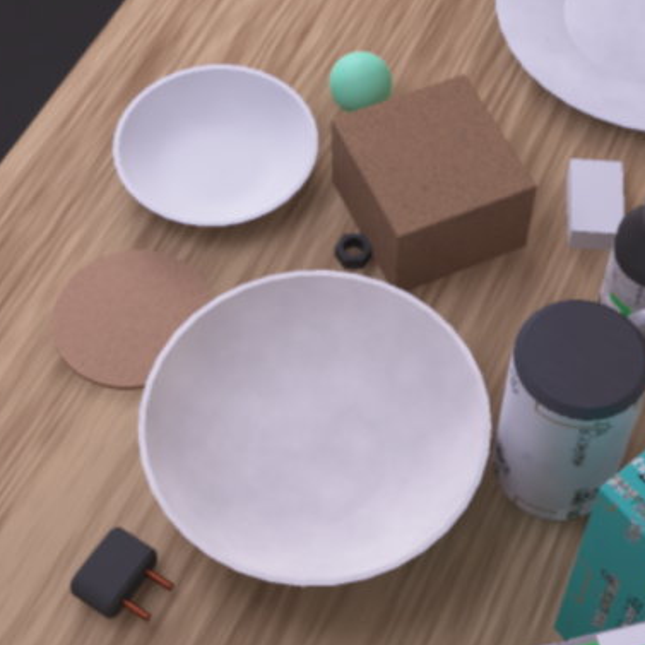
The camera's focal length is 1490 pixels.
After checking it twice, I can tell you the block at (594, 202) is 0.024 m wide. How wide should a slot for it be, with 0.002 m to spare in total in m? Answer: 0.026 m.
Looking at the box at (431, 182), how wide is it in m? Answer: 0.079 m.
